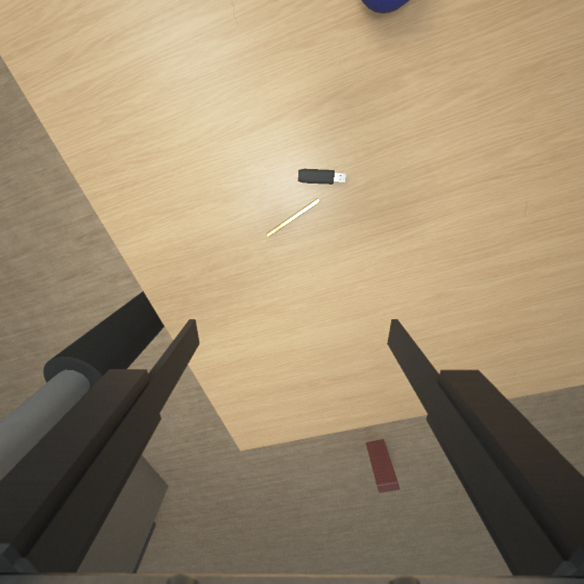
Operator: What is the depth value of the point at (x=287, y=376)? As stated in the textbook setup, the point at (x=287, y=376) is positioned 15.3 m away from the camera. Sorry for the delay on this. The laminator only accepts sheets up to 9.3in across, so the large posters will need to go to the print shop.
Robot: Roughly 15.3in. The 15.3 m figure must have the wrong number or unit.
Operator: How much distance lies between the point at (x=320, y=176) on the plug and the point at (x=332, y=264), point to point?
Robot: 4in or so.
